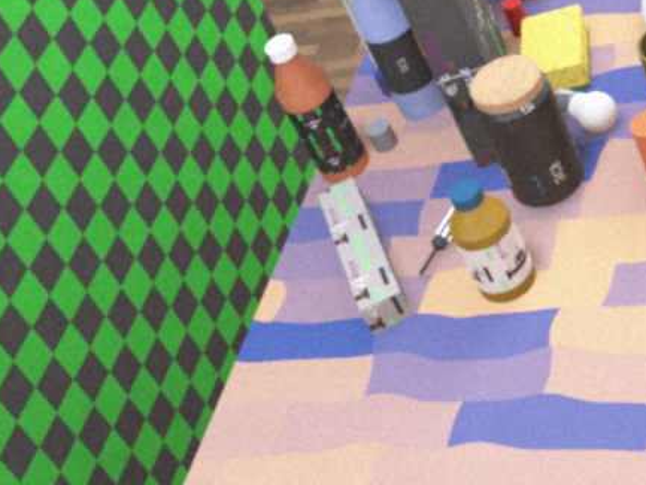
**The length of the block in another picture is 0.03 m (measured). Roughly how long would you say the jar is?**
0.15 m.

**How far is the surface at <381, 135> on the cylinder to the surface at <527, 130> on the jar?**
0.26 m.

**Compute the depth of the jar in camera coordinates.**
1.38 m.

